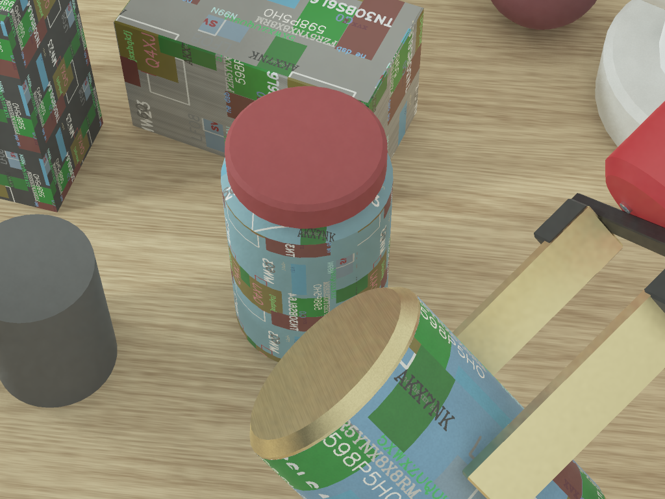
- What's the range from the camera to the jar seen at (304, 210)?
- 0.525 metres
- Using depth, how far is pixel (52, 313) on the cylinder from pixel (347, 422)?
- 0.187 metres
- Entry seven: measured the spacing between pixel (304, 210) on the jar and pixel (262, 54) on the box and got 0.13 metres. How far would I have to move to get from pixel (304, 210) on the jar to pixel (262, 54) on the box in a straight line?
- 0.13 metres
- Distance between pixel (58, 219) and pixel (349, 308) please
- 0.171 metres
